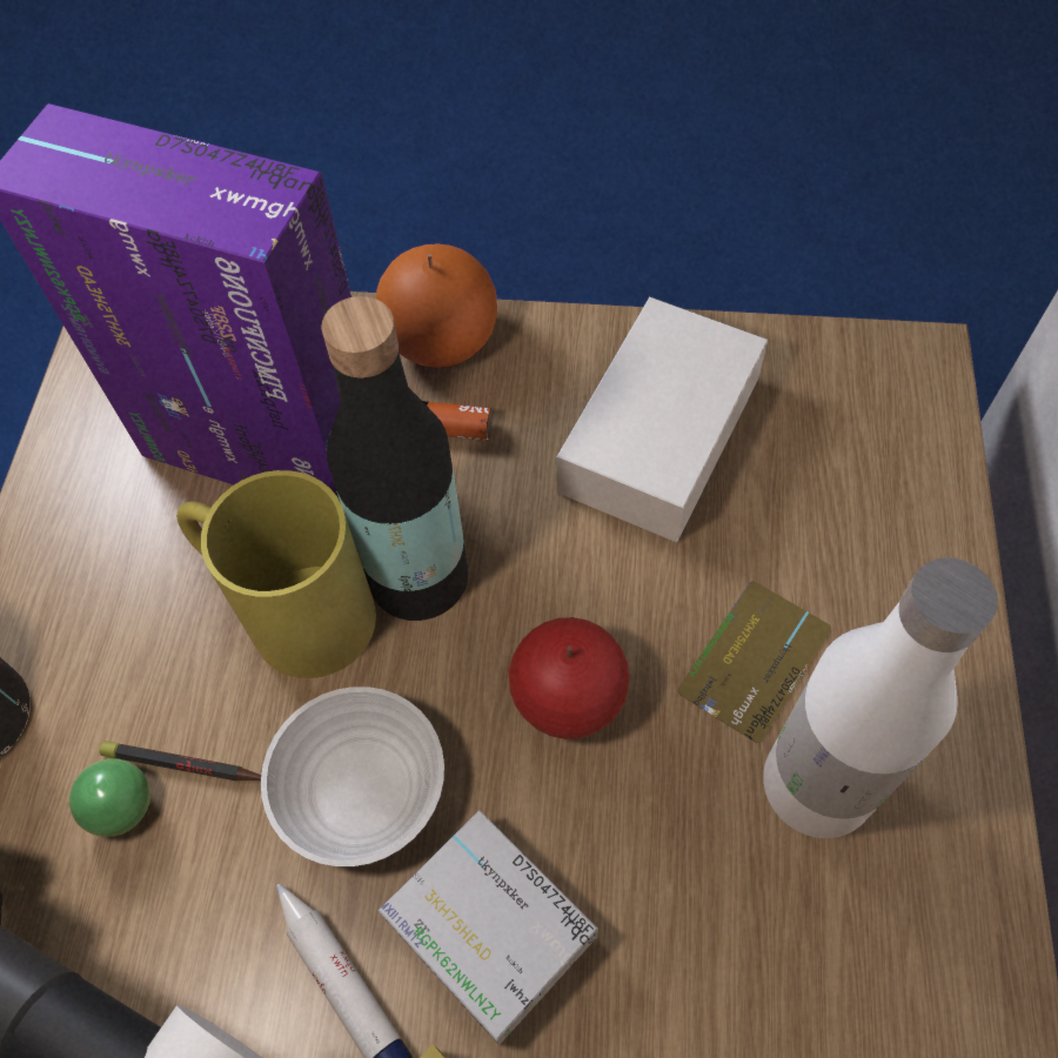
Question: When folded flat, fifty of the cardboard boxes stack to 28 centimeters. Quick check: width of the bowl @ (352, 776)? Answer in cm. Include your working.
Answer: Depth ≈ 57.1 cm
Endpoints: (261, 776), (443, 776)
Size in pixels = 443 − 261 = 182 px
Focal length ≈ 1100 px
Physical size = depth × size in pixels ÷ focal length = 57.1 × 182 ÷ 1100 = 9.4 cm
